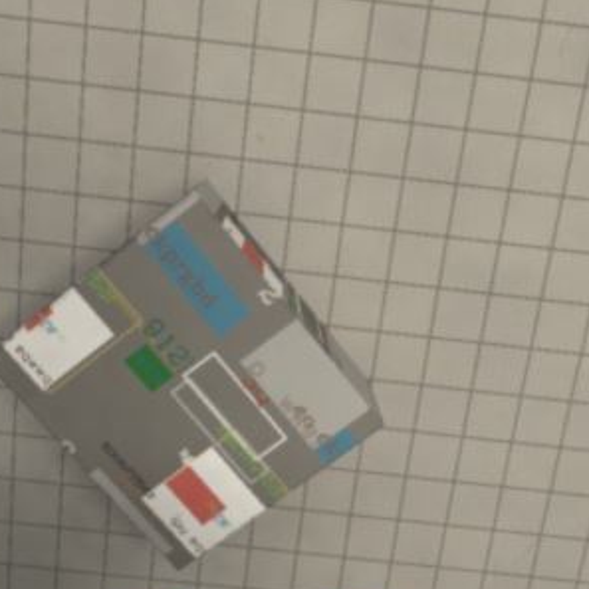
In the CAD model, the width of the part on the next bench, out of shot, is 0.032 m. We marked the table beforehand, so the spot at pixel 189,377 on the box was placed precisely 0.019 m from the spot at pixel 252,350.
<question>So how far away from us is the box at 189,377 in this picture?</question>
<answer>0.198 m.</answer>
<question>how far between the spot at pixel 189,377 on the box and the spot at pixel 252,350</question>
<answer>0.019 m.</answer>
